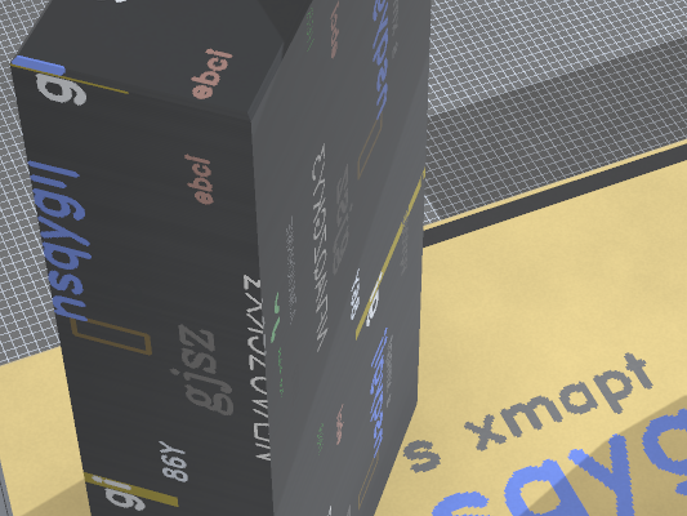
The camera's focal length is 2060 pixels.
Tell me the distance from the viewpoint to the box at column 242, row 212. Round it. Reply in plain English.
The z-distance from the camera to the box at column 242, row 212 is 30 centimeters.

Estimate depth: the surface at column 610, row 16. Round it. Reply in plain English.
The camera depth at the surface at column 610, row 16 is 184 centimeters.

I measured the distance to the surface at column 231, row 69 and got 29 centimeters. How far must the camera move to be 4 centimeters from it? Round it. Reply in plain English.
It works out to 25 centimeters.

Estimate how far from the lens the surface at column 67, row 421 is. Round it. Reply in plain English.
The depth of the surface at column 67, row 421 is 48 centimeters.

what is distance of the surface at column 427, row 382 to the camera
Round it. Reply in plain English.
The surface at column 427, row 382 has a depth from the camera of 48 centimeters.

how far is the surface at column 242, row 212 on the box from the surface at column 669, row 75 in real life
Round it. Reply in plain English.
The segment joining the surface at column 242, row 212 on the box and the surface at column 669, row 75 has a length of 151 centimeters.

